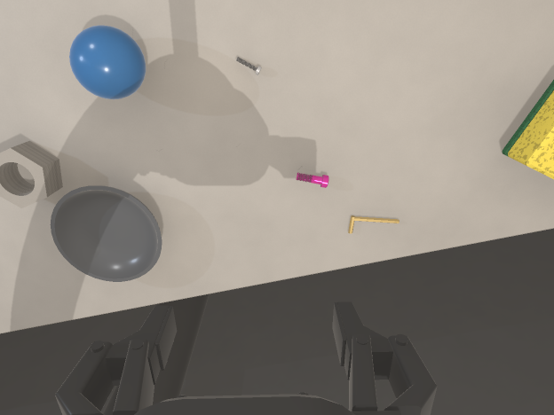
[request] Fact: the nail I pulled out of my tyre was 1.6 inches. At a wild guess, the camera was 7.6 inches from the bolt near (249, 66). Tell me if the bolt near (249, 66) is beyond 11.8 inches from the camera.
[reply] no
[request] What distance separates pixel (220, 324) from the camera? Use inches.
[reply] 31.3 inches
